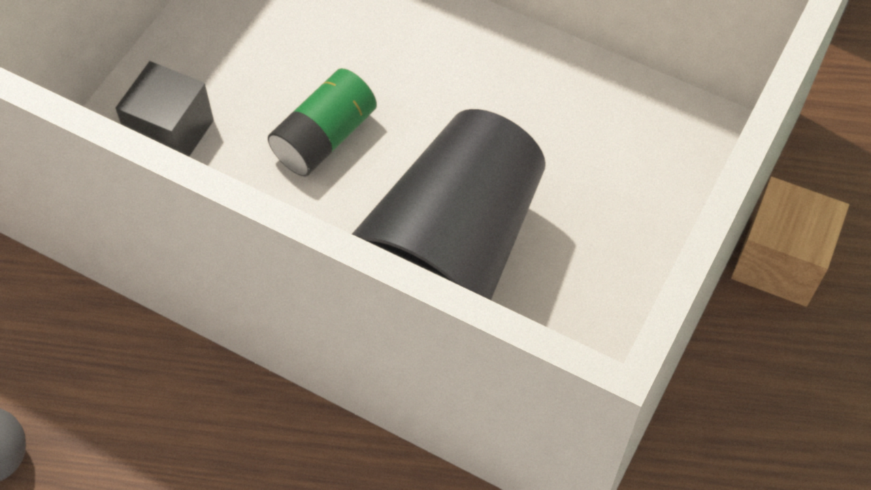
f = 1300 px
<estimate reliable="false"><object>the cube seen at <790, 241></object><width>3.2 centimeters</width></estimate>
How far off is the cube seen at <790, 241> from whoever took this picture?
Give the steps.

Real size ≈ 4.5 cm
Endpoints: (750, 226), (830, 256)
Apparent size = √((830 - 750)² + (256 - 226)²) = 85 px
Distance = focal length · real size / apparent size = 1300 · 4.5 / 85 = 68.8 cm
